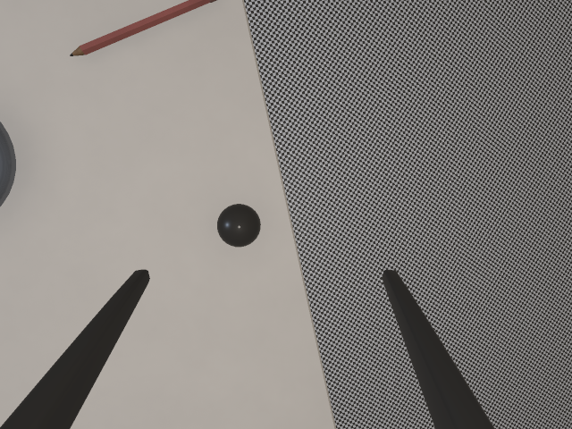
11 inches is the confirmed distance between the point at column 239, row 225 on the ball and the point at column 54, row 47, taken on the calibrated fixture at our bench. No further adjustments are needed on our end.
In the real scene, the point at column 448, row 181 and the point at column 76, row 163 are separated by 58.6 inches, point to point.
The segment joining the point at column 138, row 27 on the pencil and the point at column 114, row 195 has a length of 7.3 inches.
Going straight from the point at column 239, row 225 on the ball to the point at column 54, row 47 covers 11 inches.
